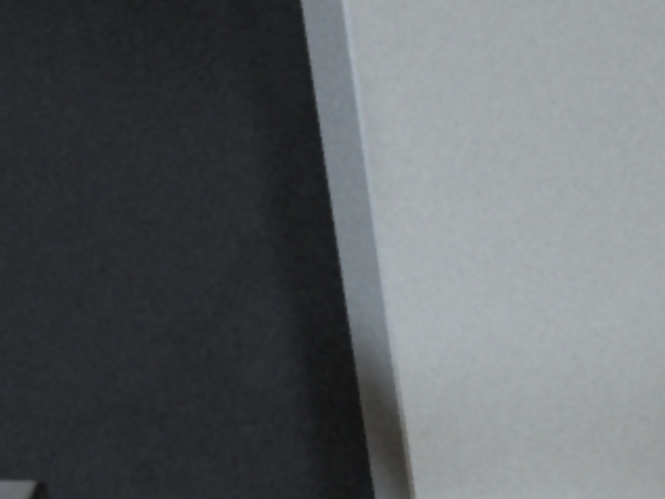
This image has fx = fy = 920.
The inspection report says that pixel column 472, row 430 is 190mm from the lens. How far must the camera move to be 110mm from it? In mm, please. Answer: 80mm
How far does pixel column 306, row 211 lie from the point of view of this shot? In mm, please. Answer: 199mm
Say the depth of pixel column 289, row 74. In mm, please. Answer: 193mm
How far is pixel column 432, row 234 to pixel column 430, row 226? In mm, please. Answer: 2mm
